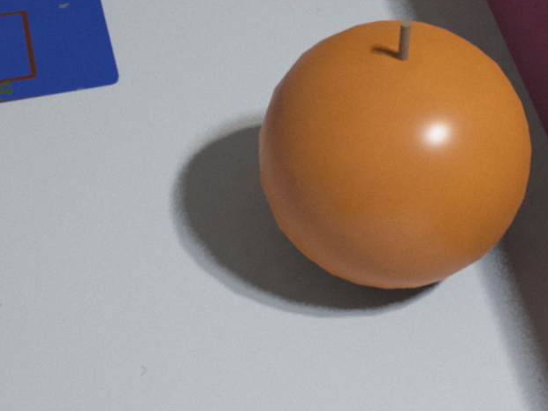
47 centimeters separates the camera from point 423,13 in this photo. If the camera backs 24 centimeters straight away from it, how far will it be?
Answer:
Going by the figure you gave, it's 71 centimeters.
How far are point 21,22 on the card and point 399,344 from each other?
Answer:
Point 21,22 on the card and point 399,344 are 22 centimeters apart.
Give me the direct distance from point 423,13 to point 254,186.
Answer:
Point 423,13 and point 254,186 are 12 centimeters apart.
